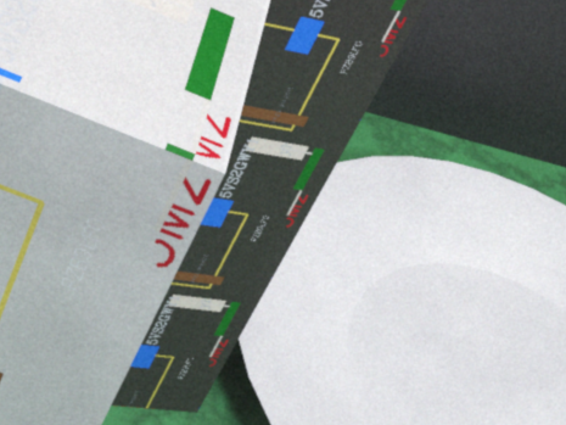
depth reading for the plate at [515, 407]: 499mm
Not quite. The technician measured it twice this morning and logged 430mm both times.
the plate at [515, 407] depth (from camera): 430mm
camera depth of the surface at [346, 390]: 405mm
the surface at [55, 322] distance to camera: 214mm
